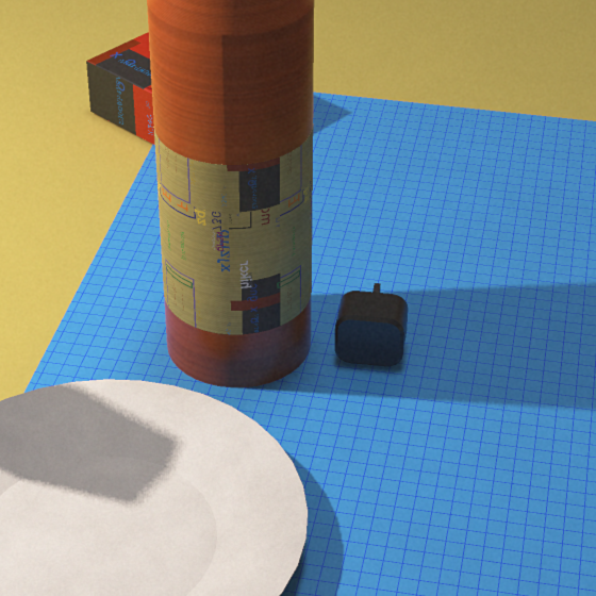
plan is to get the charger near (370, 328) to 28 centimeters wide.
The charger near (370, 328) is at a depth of 94.2 centimeters.
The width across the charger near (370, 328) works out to 4.1 centimeters.
